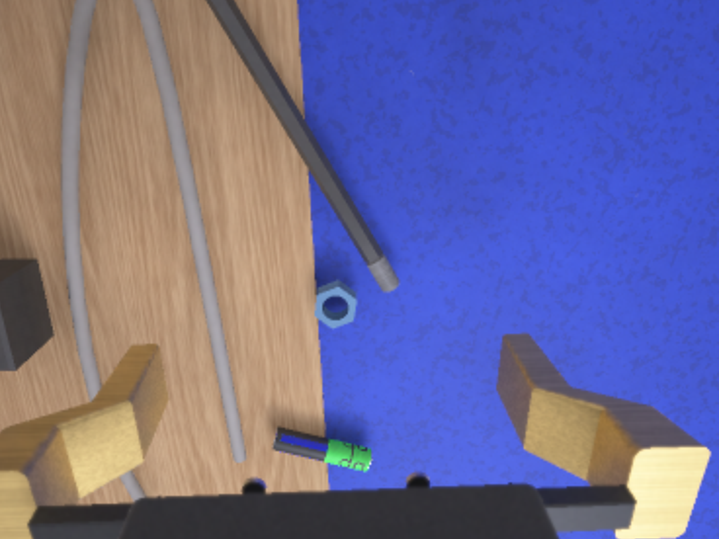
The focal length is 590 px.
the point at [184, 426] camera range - 26cm.
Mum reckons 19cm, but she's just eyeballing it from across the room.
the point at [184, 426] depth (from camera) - 26cm.
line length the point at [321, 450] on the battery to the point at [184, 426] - 6cm.
